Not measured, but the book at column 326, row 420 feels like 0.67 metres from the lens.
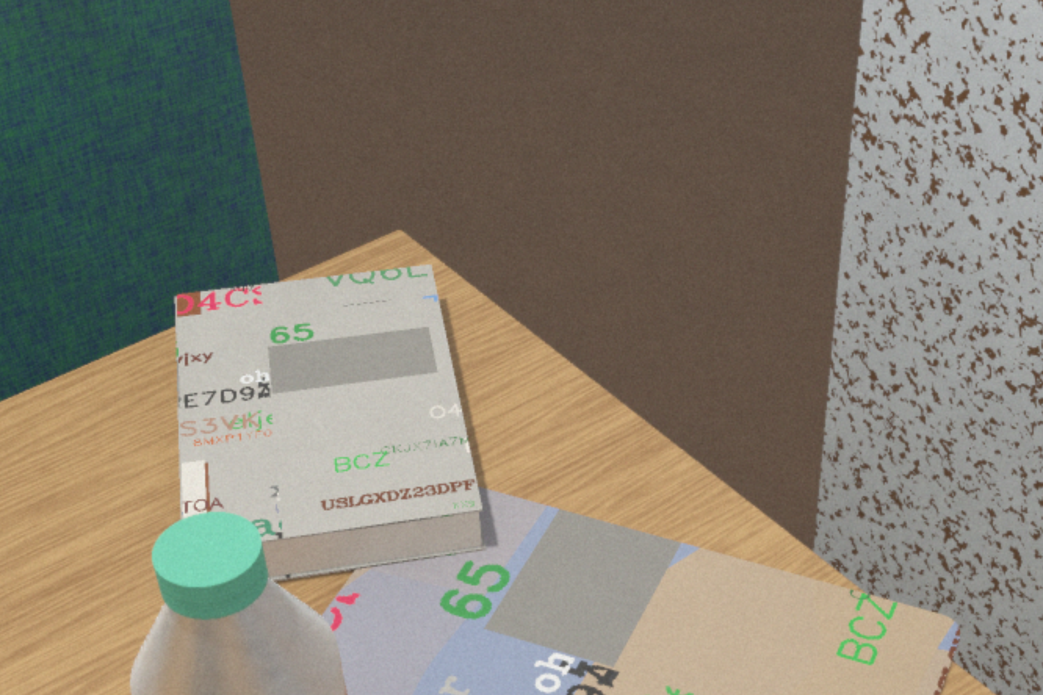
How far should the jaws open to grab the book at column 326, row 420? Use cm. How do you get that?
Depth: about 73.8 cm
Edge pixels: (179, 443), (461, 409)
Span in the image = sqrt((461 - 179)^2 + (443 - 409)^2) = 284 px
Focal length: about 1740 px
Physical span = depth * span in the image / focal length = 73.8 * 284 / 1740 = 12.0 cm
